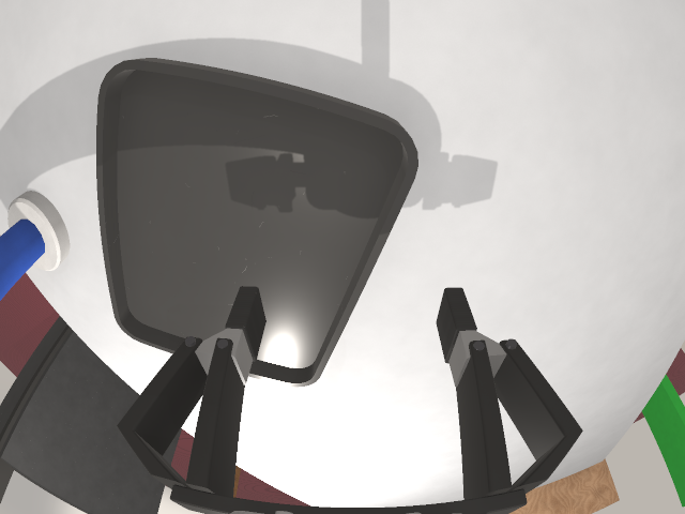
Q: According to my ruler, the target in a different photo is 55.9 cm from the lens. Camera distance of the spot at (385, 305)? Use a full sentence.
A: The distance from the camera to the spot at (385, 305) is 29.7 cm.
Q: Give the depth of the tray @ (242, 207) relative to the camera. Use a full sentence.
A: Measured from the camera, the tray @ (242, 207) is 23.9 cm away.
